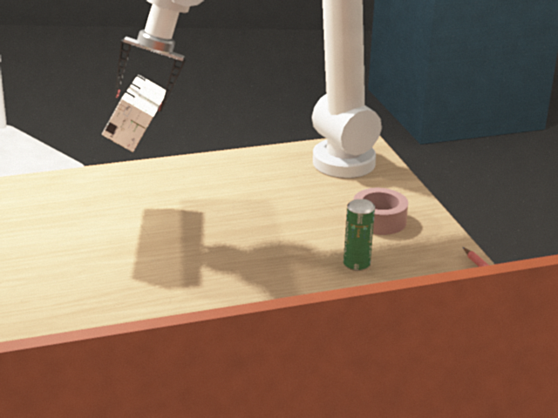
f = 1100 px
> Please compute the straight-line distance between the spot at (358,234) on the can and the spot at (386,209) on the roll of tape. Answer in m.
0.25
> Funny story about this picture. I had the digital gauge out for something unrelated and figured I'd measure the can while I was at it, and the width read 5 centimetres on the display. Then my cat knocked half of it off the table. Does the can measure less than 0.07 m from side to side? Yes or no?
yes
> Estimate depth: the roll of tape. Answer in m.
2.27
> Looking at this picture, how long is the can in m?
0.14
